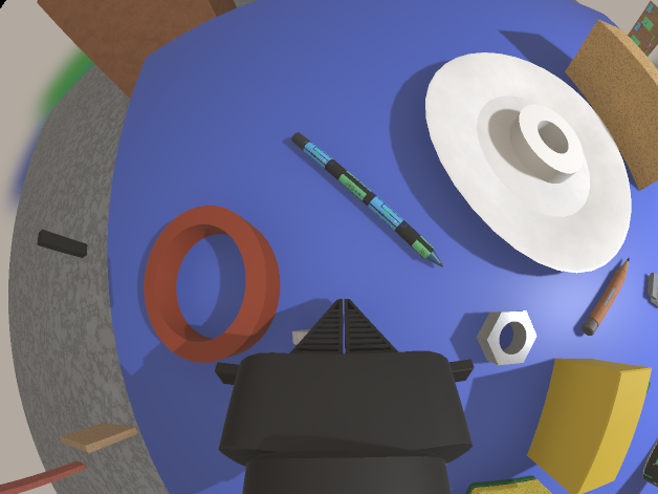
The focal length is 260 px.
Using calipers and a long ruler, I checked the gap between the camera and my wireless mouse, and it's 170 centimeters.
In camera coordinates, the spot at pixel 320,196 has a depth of 18 centimeters.
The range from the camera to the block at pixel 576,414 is 8 centimeters.
